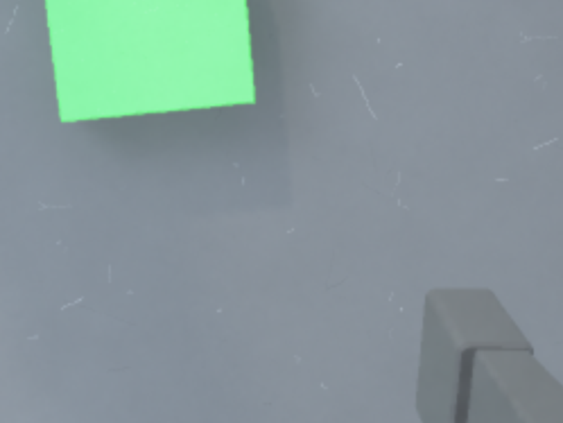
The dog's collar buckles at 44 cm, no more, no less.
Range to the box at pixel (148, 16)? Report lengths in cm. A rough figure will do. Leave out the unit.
38
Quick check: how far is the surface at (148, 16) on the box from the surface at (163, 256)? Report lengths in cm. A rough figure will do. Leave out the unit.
10
